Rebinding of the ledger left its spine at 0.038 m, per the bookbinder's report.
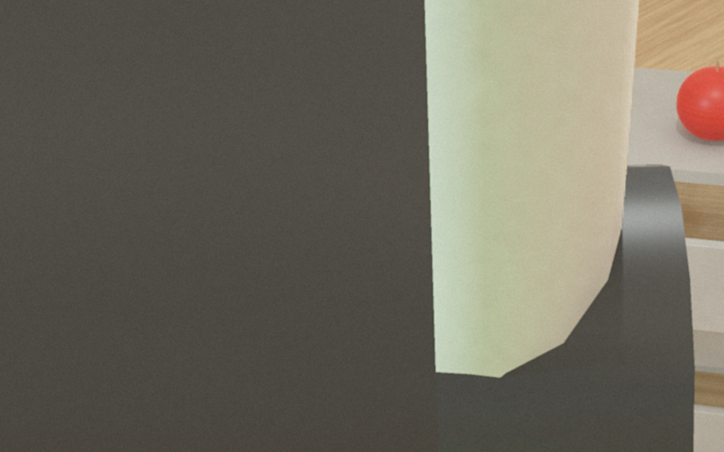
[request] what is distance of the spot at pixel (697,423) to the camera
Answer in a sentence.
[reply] The range from the camera to the spot at pixel (697,423) is 1.741 m.
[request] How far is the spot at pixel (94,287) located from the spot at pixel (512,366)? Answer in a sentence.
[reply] The spot at pixel (94,287) and the spot at pixel (512,366) are 0.238 m apart.
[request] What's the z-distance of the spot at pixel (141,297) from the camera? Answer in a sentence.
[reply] Seen from the camera, the spot at pixel (141,297) lies at a depth of 0.139 m.
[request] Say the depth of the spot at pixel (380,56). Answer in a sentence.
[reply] The distance from the camera to the spot at pixel (380,56) is 0.141 m.
